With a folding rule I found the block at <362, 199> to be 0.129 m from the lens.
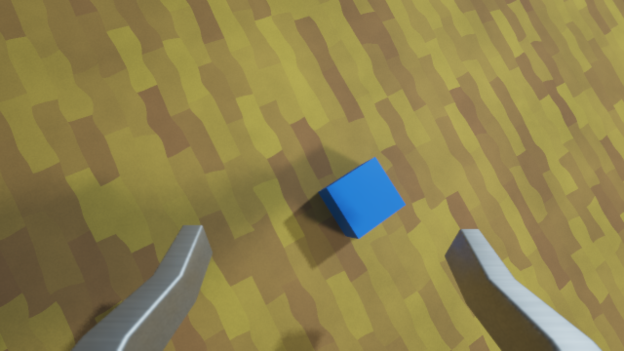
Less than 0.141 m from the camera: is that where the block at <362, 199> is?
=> Yes.
